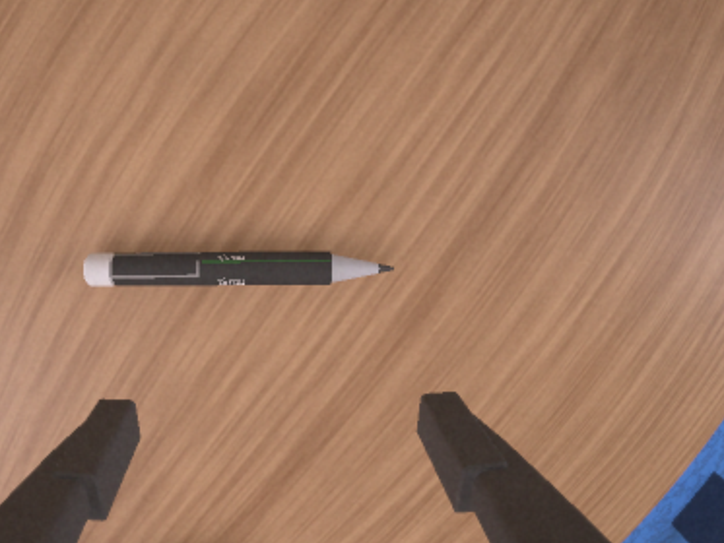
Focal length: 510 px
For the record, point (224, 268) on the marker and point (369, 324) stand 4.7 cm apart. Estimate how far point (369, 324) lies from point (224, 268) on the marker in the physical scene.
4.7 cm
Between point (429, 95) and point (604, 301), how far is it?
9.2 cm
